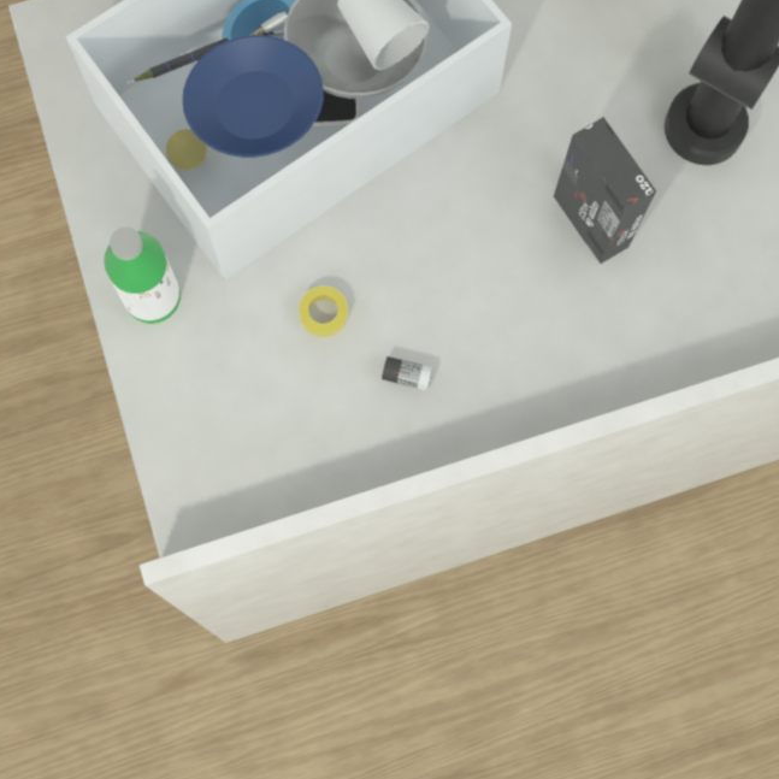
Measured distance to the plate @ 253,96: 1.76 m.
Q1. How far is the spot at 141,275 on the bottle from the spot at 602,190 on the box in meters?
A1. 0.52

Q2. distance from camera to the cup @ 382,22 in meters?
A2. 1.73

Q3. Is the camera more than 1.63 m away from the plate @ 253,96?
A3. yep

